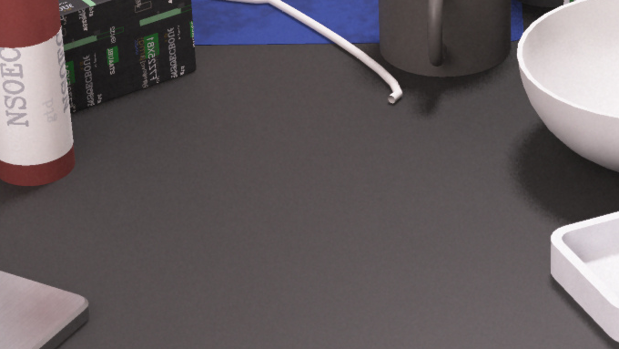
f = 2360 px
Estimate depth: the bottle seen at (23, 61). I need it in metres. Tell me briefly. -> Around 1.44 meters.
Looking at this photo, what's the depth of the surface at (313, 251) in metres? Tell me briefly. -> About 1.4 meters from the camera.
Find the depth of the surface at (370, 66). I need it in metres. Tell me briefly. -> Maybe 1.59 meters.
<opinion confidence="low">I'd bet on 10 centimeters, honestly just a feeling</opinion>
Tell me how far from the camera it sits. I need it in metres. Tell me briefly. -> That's 1.59 meters.
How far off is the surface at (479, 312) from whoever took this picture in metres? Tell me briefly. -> The depth is 1.34 meters.
